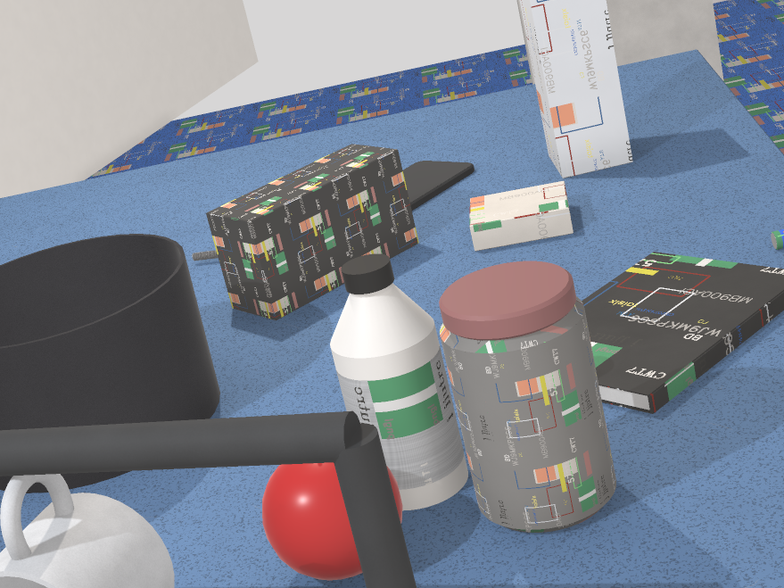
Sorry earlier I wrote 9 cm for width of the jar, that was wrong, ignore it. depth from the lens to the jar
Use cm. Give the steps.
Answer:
Physical size ≈ 8.1 cm
Edge pixels: (458, 412), (598, 381)
Size in the image = sqrt((598 - 458)^2 + (412 - 381)^2) = 143 px
Focal length ≈ 1480 px
Depth = focal length * physical size / size in the image = 1480 * 8.1 / 143 = 83.8 cm
